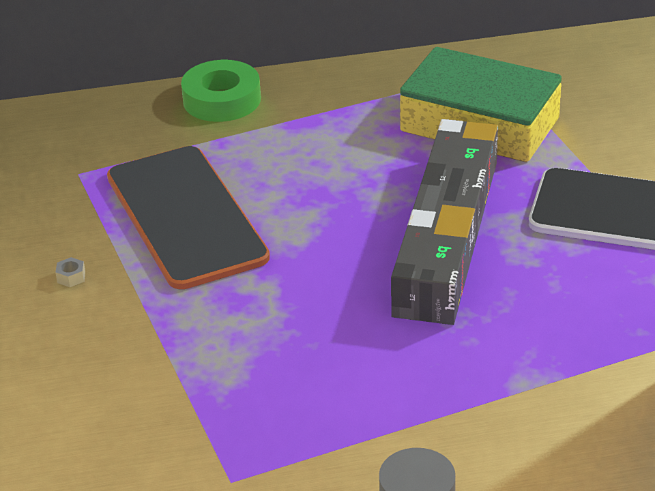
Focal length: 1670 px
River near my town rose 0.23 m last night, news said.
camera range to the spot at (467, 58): 1.34 m
